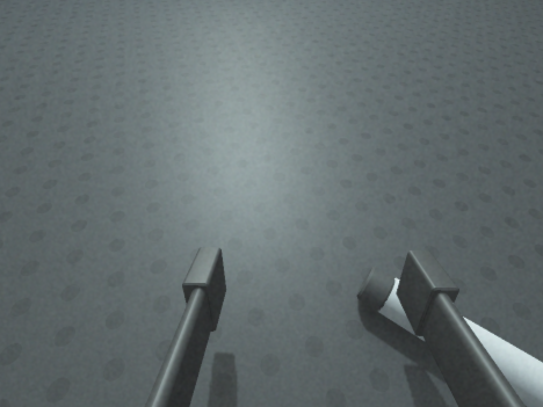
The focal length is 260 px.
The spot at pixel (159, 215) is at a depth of 0.146 m.
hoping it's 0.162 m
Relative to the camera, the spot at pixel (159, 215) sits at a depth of 0.146 m.
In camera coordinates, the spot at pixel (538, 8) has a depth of 0.385 m.
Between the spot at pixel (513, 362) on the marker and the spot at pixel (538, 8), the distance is 0.566 m.
